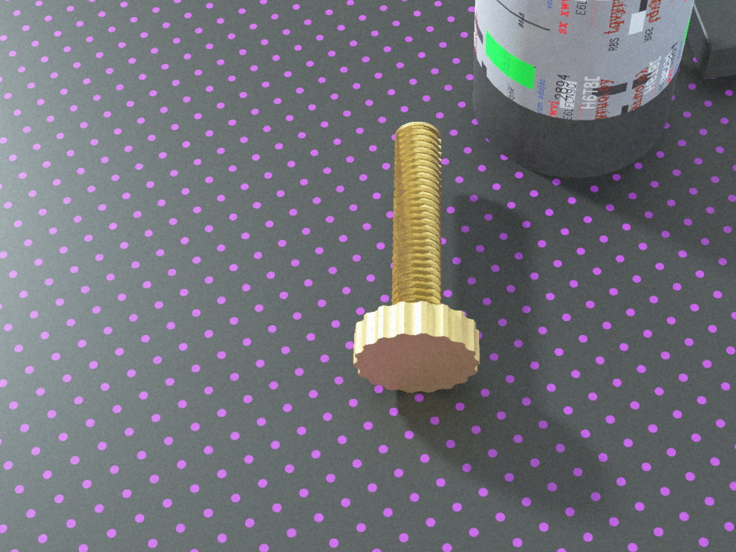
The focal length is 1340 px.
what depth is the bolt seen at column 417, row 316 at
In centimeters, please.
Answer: 49.6
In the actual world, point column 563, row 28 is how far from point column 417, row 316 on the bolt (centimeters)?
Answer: 12.2
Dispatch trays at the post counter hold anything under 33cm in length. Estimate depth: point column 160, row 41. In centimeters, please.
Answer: 63.7
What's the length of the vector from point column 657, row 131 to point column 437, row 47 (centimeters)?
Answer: 11.2
